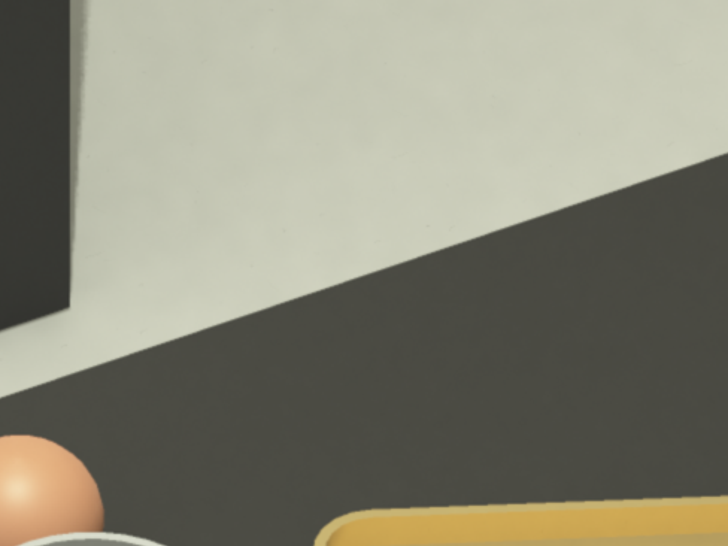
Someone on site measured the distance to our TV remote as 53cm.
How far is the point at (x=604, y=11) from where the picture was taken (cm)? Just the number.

350

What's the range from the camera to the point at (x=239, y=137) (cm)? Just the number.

336

